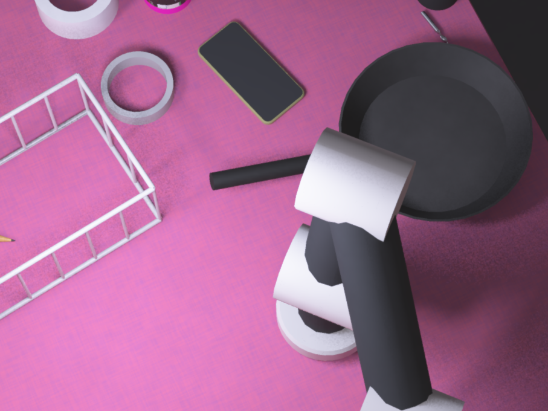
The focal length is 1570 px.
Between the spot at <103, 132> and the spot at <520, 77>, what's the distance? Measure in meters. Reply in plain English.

I get 1.11 m.

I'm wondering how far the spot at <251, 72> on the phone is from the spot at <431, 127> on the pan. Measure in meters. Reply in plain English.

They're about 0.24 m apart.

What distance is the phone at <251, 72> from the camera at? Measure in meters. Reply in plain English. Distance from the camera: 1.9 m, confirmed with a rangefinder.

That's given as 1.9 m.

